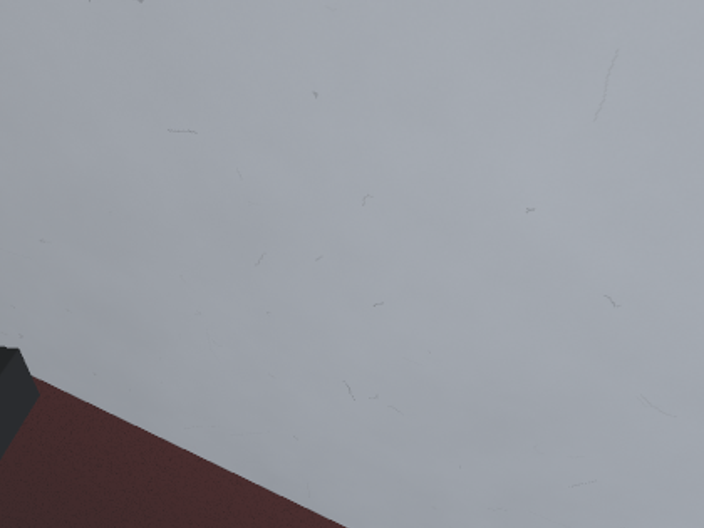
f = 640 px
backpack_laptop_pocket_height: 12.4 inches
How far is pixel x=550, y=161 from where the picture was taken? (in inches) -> 6.1 inches
